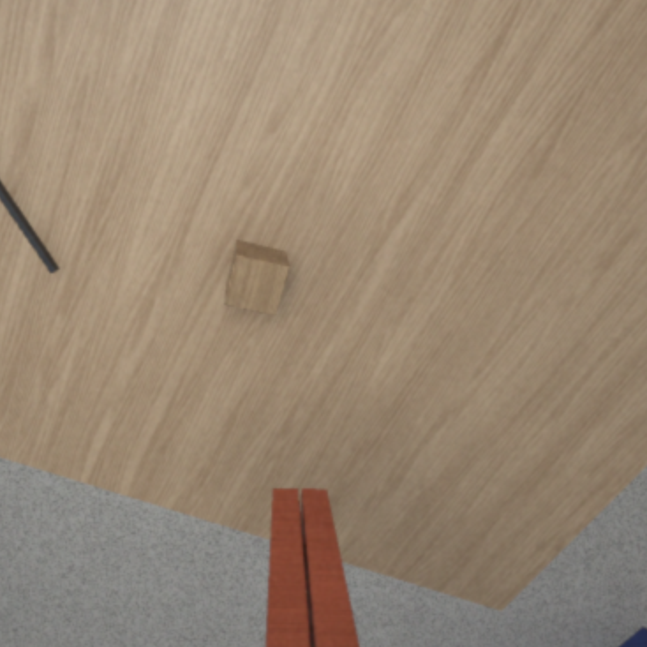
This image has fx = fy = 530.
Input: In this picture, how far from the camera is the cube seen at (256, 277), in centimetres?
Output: 31.9 cm.
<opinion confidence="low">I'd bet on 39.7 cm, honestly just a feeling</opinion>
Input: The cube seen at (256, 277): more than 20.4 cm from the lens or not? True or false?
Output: True.
